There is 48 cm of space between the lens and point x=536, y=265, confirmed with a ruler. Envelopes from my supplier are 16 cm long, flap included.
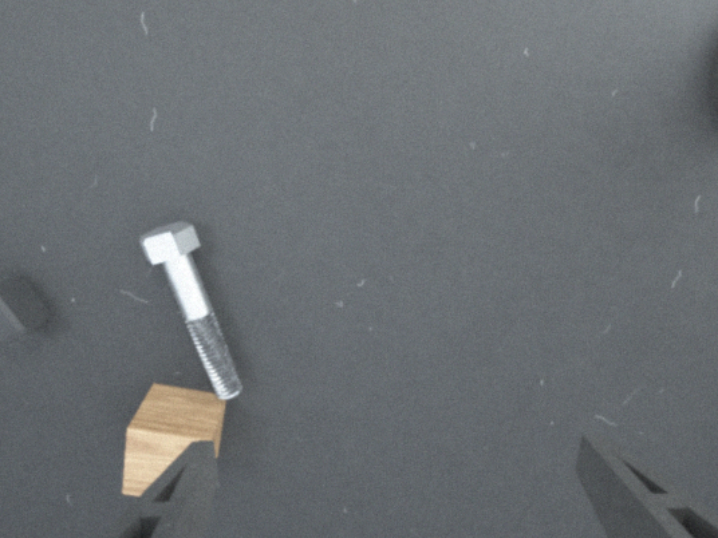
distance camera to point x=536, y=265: 48 cm
